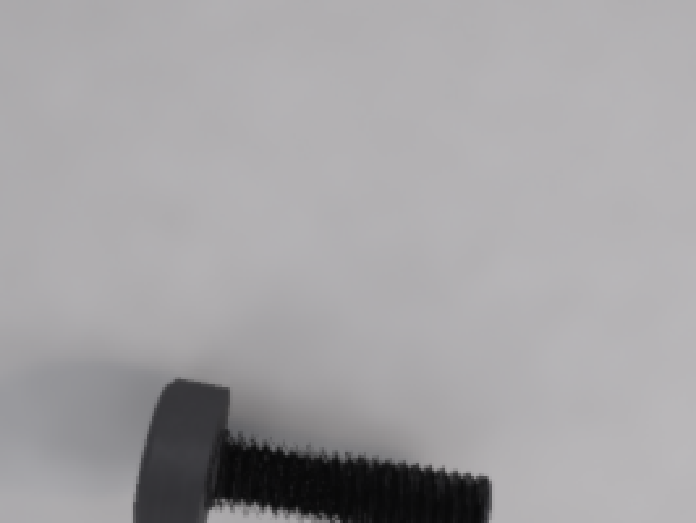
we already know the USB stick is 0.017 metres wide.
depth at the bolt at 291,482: 0.176 metres
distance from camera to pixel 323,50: 0.165 metres
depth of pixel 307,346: 0.187 metres
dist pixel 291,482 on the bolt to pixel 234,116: 0.065 metres
